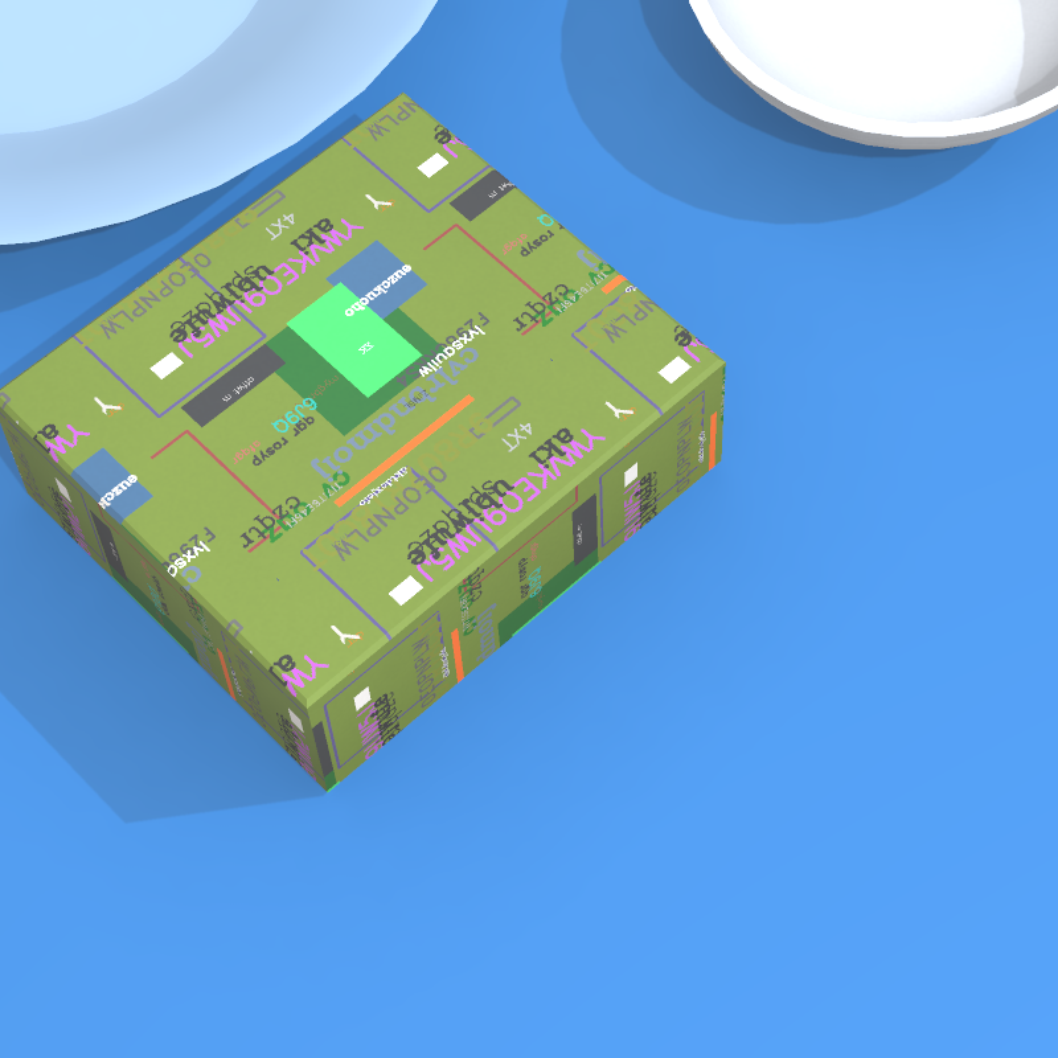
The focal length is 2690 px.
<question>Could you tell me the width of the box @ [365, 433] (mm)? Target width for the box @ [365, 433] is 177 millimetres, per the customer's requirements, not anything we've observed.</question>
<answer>About 89 millimetres</answer>
